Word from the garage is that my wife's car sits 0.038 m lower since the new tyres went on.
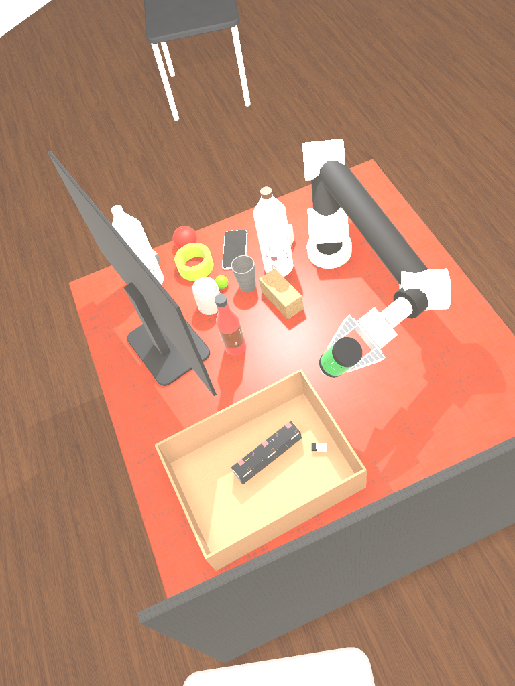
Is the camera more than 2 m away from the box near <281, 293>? no
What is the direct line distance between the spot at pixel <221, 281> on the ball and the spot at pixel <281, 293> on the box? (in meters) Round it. 0.2
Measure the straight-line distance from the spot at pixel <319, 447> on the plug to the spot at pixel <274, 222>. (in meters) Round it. 0.6
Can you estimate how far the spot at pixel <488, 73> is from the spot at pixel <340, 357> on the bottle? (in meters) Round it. 2.4
